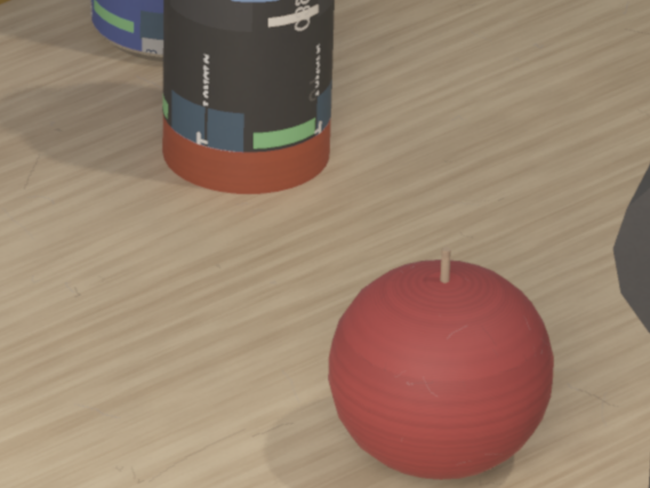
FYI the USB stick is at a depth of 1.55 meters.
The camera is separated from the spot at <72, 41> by 1.73 meters.
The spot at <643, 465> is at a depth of 1.52 meters.
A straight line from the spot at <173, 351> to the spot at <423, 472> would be 0.11 meters long.
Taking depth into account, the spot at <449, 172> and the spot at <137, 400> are 0.16 meters apart.
